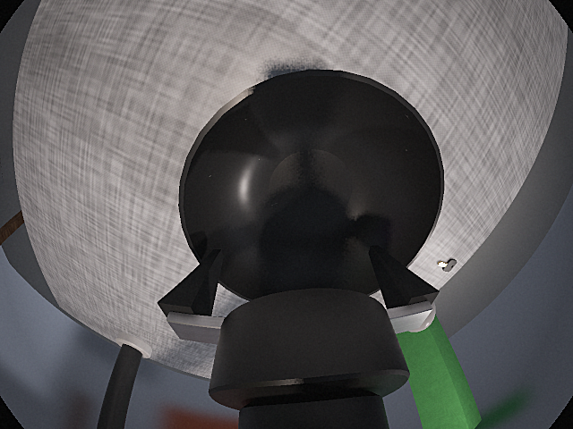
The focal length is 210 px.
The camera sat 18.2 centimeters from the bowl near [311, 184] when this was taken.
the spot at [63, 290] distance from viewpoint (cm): 28.8
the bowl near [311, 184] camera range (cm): 18.2
